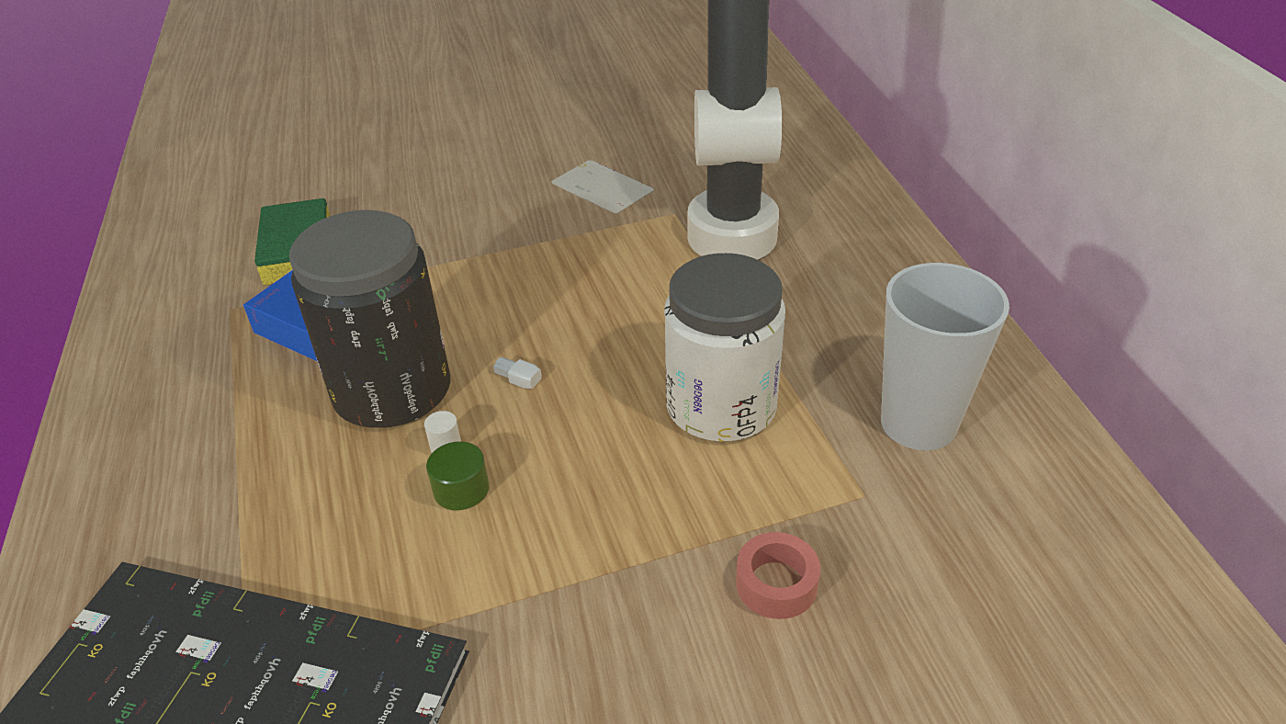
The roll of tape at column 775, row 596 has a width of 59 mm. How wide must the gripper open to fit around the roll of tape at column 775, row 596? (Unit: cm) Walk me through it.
Physical size = 5.9 cm (given)
There's nothing to calculate: the width is 5.9 cm.
